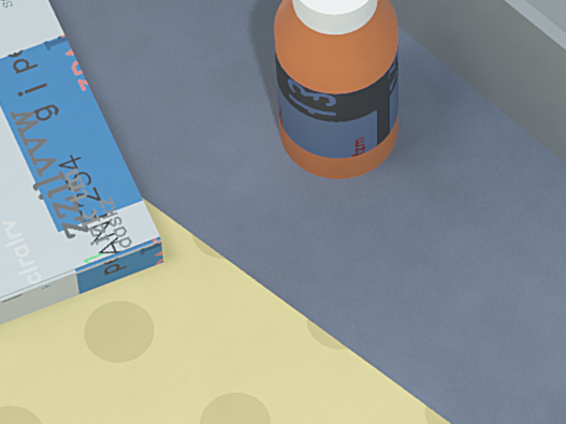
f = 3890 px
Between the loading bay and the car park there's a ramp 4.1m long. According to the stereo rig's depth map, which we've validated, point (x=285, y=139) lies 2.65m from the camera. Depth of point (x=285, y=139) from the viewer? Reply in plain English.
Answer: Using the given value, 2.65m.
